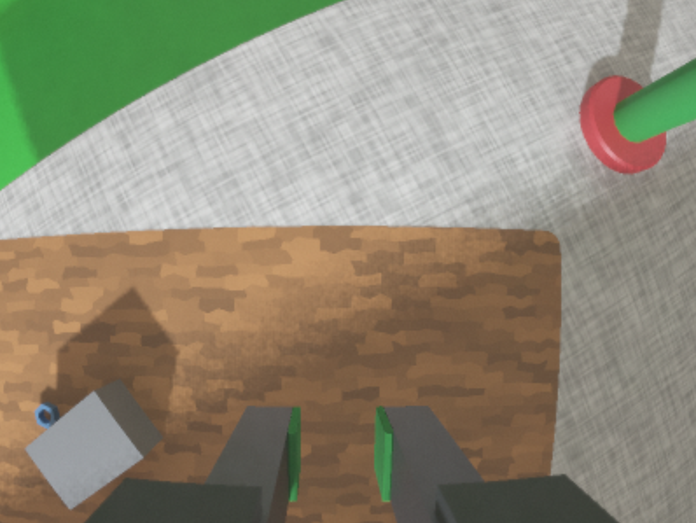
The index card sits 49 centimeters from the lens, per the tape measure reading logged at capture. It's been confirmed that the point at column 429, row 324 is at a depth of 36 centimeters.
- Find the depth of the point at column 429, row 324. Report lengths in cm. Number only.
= 36
